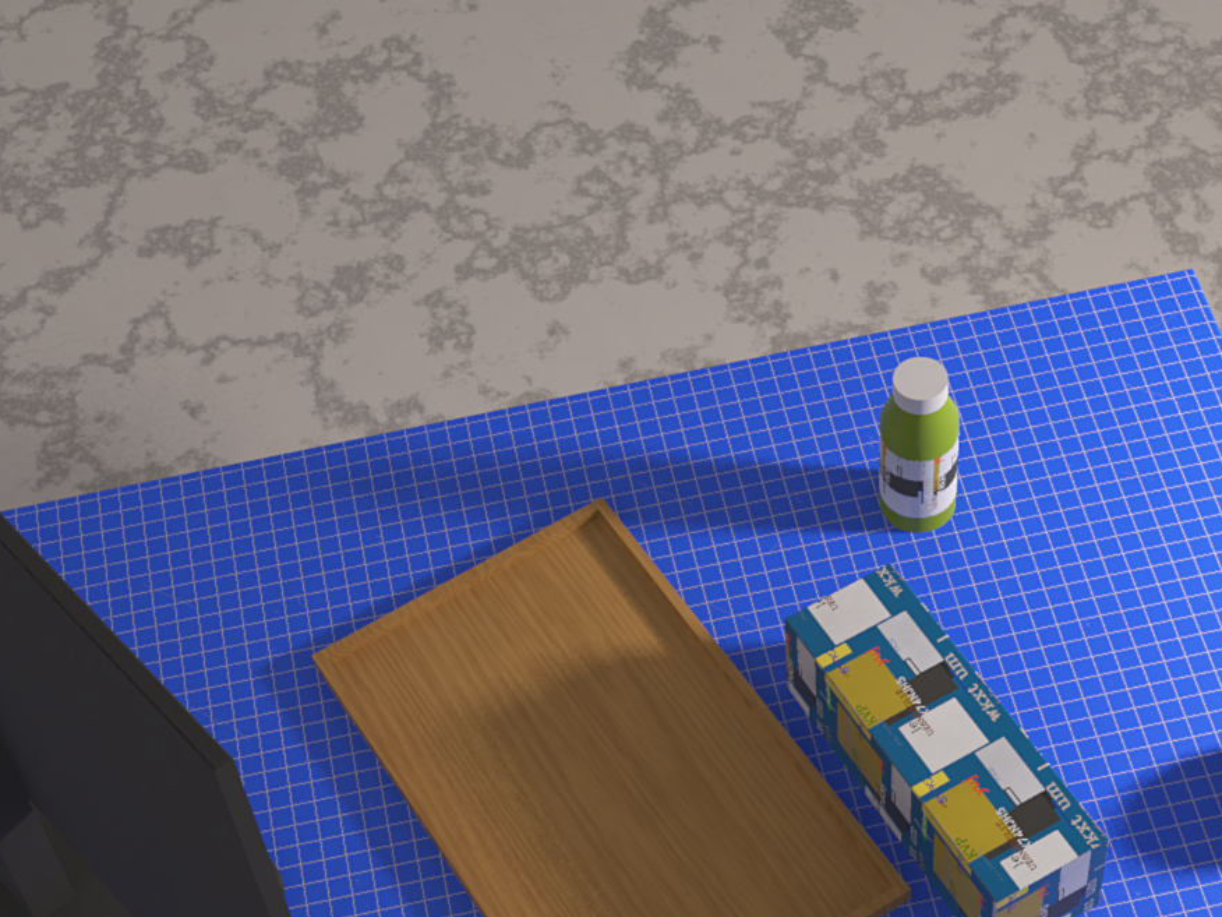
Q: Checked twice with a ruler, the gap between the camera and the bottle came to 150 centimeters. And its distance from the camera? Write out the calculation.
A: Depth = 150.0 cm, as given
There's nothing to calculate: the depth is 150.0 cm.
